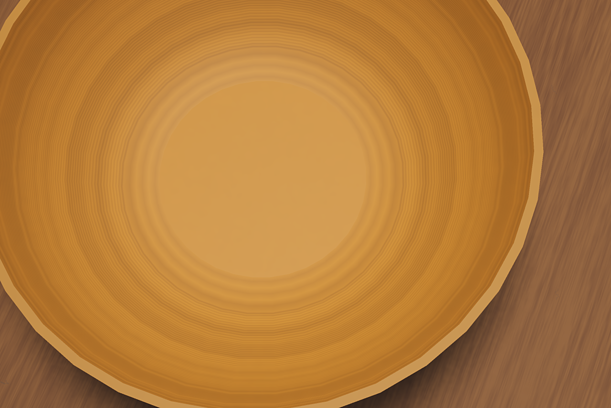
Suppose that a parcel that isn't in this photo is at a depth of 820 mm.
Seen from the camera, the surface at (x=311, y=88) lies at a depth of 400 mm.
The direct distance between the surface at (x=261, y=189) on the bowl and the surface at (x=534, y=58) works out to 118 mm.
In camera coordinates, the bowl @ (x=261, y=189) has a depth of 388 mm.
